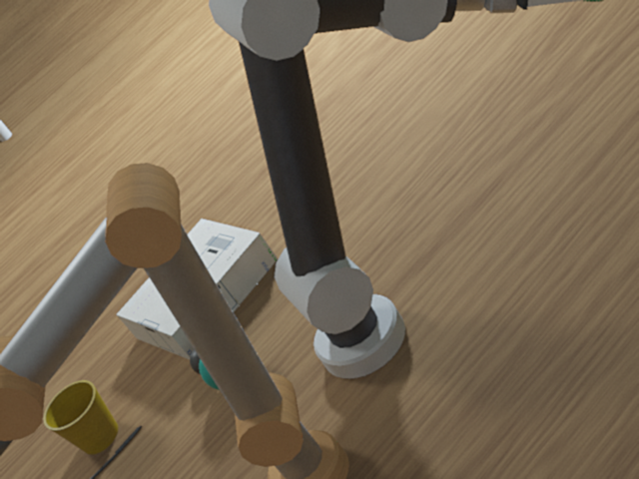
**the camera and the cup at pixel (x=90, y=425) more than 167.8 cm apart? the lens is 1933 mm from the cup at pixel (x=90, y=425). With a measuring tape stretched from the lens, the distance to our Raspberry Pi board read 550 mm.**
yes

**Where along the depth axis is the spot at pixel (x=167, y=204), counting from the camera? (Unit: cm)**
It's 135.2 cm away.

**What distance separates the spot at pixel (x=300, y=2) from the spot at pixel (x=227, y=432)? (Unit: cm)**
It comes to 73 cm.

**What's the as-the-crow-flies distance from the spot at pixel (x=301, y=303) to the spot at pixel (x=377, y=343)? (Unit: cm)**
It comes to 14.6 cm.

